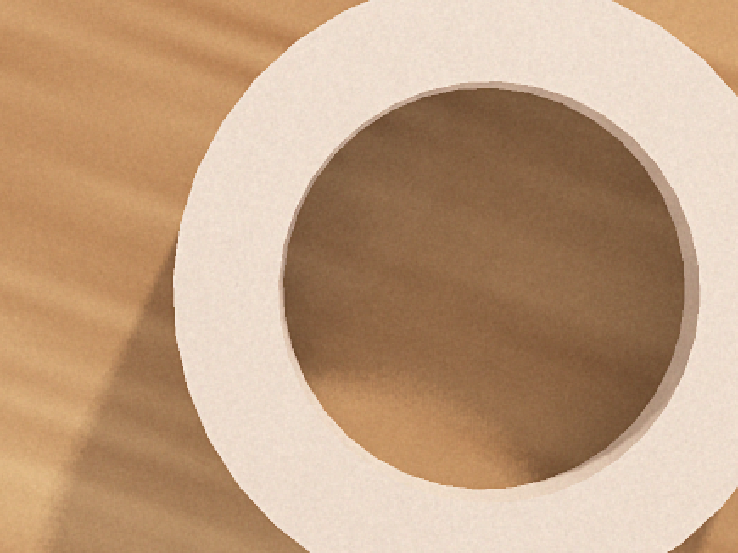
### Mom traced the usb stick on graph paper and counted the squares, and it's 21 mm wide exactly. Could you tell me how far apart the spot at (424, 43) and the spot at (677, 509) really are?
40 mm

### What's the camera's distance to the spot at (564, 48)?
377 mm

